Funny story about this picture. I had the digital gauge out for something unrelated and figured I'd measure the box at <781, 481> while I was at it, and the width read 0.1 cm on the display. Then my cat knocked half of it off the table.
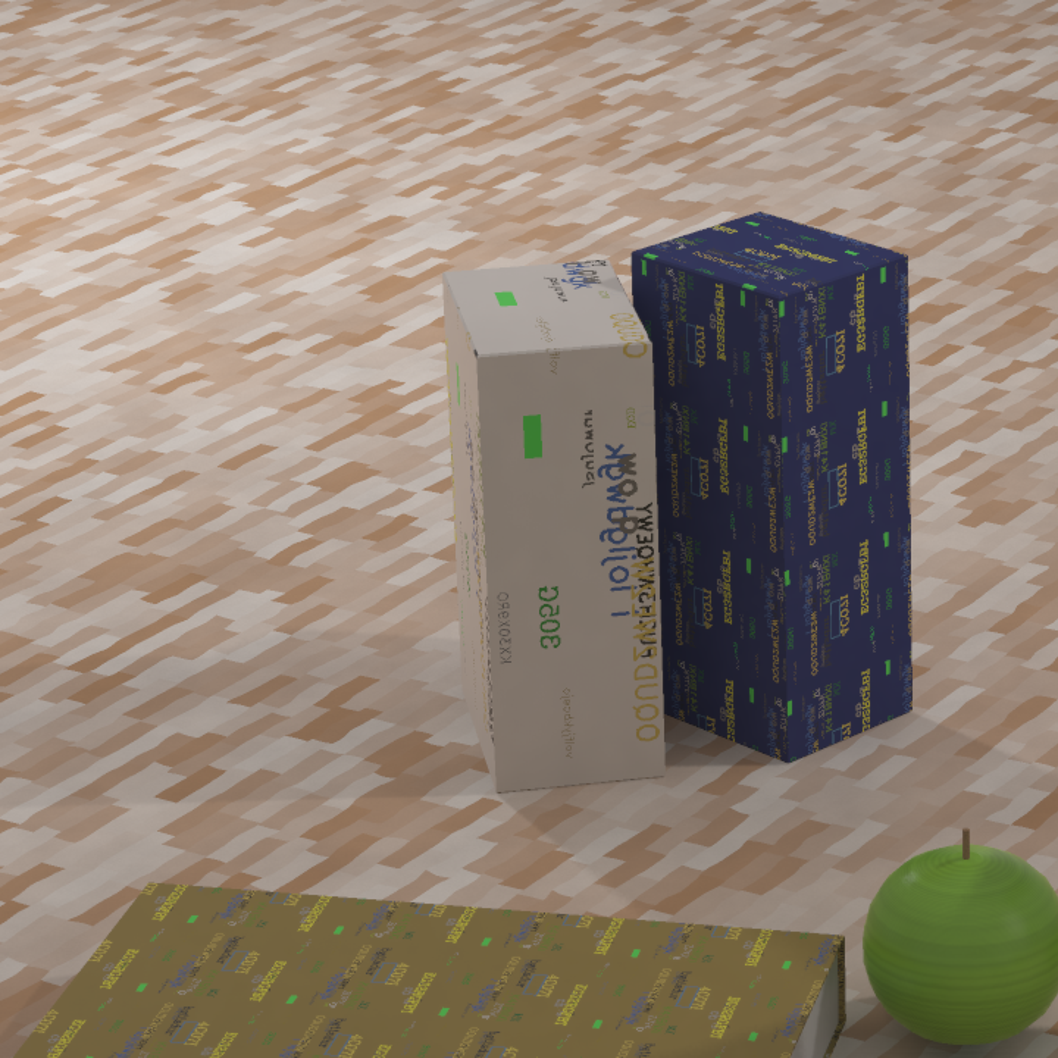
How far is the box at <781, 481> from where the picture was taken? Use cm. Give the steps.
0.1 cm can't be right, so I'll go by the picture.
Real size ≈ 9.4 cm
Opposite edges: (658, 490), (910, 484)
Apparent size = √((910 − 658)² + (490 − 484)²) = 252 px
Focal length ≈ 4670 px
Depth = focal length × real size / apparent size = 4670 × 9.4 / 252 = 174.2 cm
